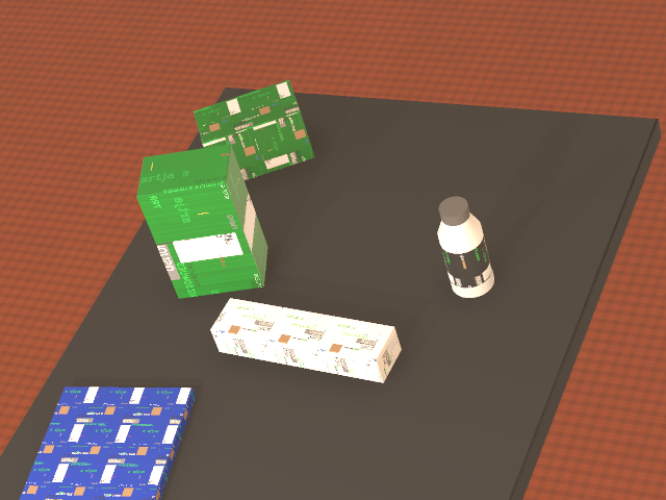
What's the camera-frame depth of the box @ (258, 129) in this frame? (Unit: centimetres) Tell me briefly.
216 cm or so.
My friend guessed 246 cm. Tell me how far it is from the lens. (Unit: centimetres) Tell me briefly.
Somewhere near 216 cm.
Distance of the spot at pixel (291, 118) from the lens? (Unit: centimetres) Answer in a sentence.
It's roughly 216 cm from the lens.
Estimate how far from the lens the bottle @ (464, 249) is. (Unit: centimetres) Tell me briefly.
193 cm or so.
